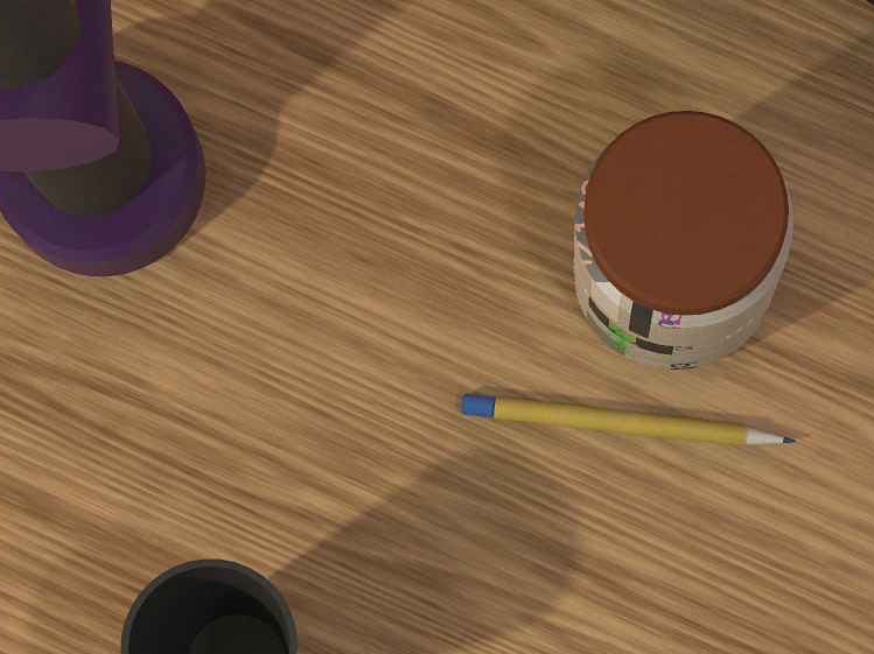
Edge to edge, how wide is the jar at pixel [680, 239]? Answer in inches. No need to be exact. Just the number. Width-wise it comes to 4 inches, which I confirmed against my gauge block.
4
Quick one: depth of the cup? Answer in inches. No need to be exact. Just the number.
51
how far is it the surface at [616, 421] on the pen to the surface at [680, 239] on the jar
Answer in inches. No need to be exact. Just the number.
6
